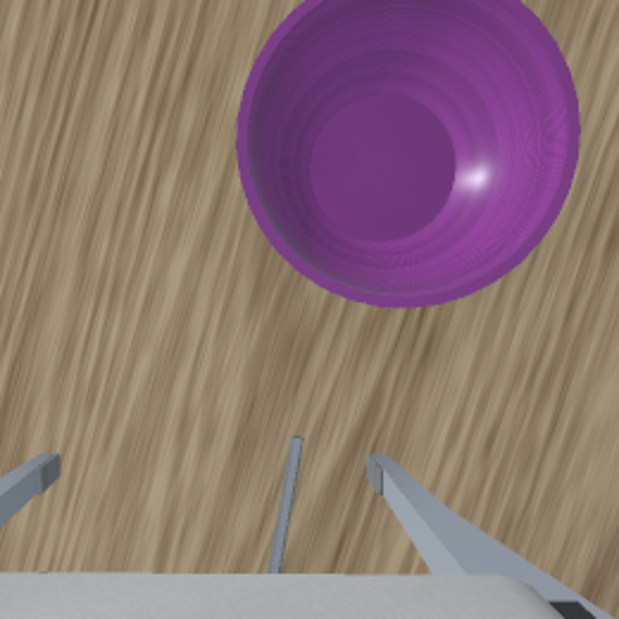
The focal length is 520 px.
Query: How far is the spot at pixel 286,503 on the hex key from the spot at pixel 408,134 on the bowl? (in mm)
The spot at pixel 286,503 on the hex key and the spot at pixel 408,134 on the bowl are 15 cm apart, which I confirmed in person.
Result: 150 mm.
